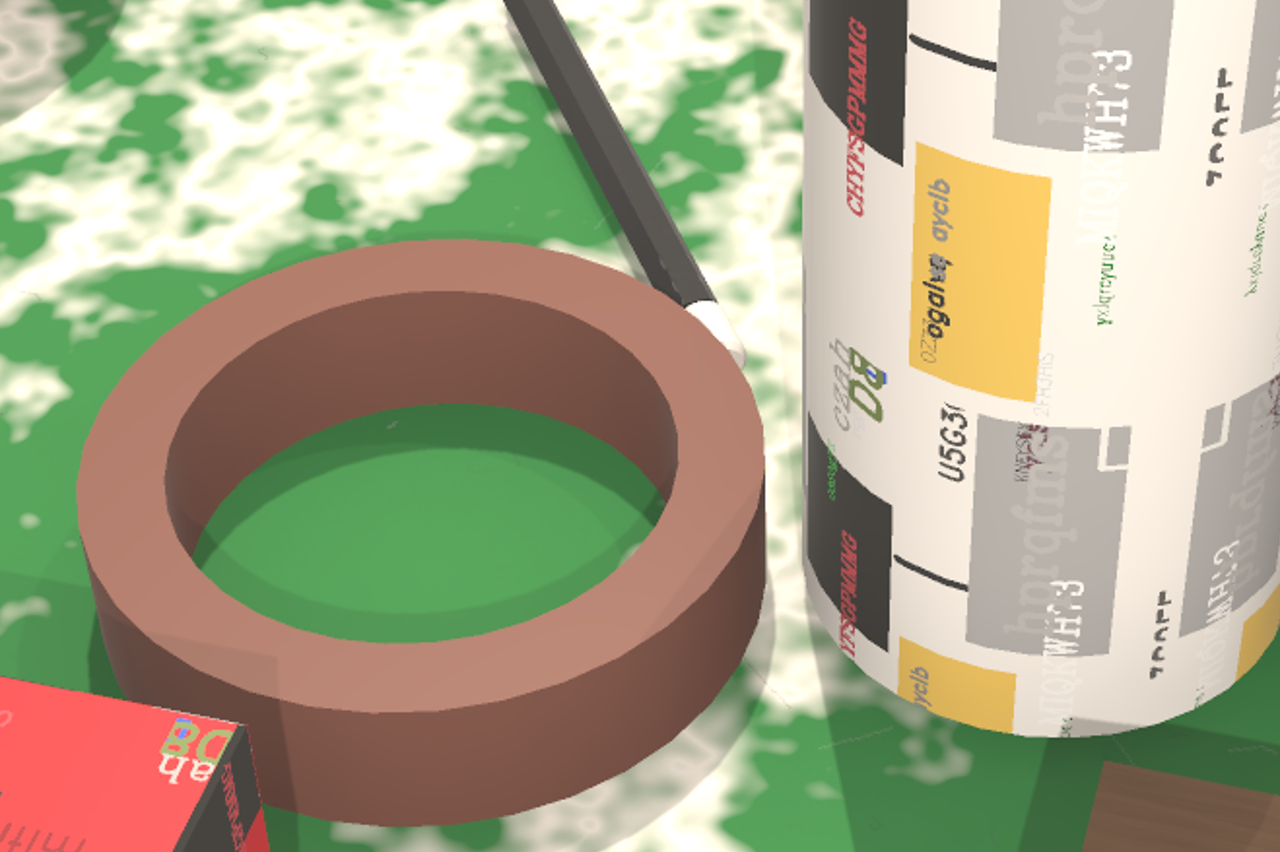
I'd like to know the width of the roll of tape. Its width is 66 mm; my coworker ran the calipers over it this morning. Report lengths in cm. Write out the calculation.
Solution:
Actual size = 6.6 cm (given)
There's nothing to calculate: the width is 6.6 cm.
